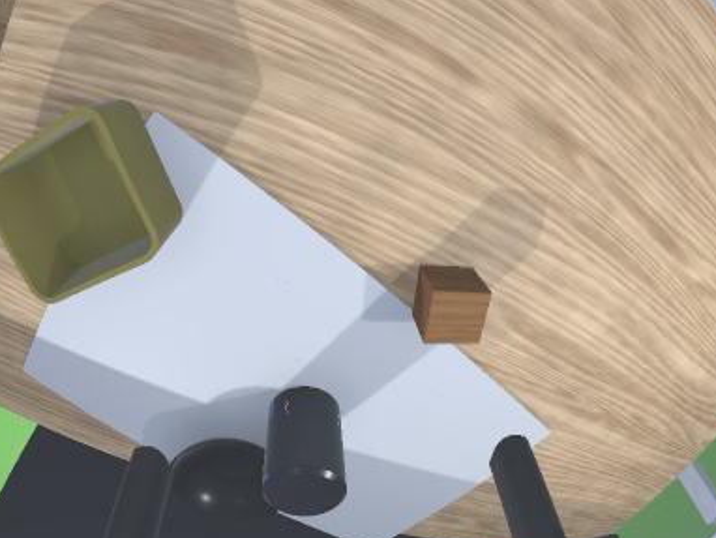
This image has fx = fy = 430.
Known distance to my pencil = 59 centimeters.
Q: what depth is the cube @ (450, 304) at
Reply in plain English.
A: Around 33.5 centimeters.
